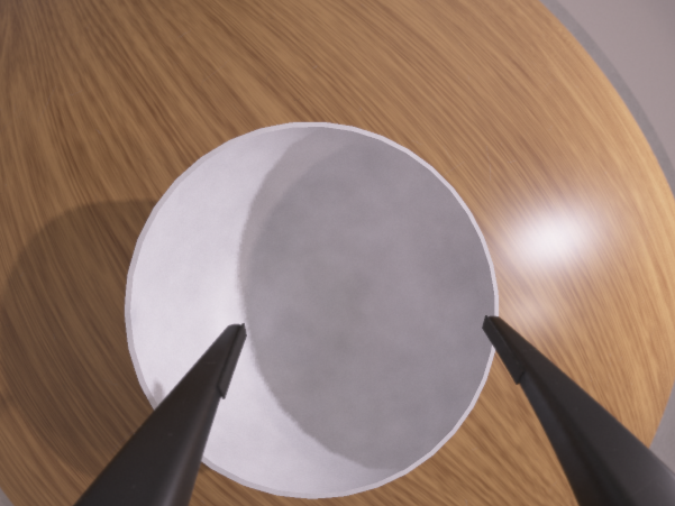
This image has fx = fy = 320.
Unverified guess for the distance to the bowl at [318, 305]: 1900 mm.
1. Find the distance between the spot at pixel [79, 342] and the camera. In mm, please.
165 mm.
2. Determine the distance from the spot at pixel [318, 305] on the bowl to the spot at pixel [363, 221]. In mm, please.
63 mm.
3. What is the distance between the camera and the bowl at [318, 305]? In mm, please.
207 mm.
